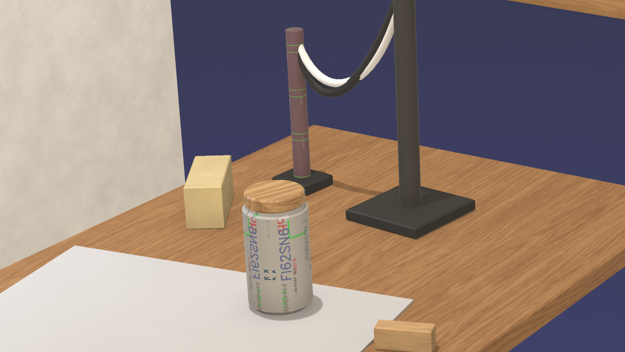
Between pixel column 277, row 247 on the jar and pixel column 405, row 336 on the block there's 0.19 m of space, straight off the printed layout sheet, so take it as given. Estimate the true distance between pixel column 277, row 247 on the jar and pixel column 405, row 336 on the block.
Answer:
0.19 m
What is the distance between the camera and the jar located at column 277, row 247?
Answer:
1.96 m
